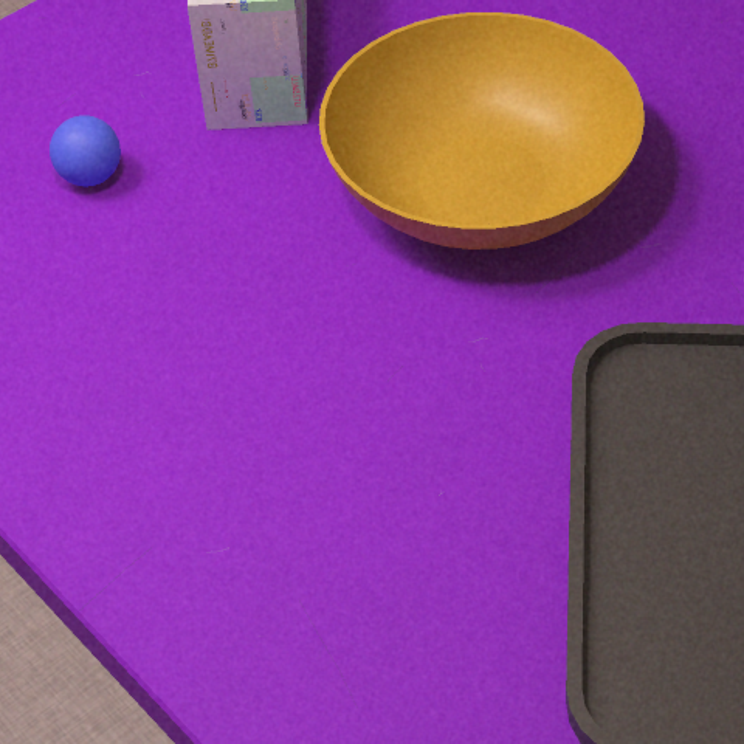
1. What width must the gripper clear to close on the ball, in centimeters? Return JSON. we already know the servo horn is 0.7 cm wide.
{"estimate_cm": 3.8}
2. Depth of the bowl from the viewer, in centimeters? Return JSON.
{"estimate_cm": 110.5}
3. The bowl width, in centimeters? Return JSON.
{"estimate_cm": 17.4}
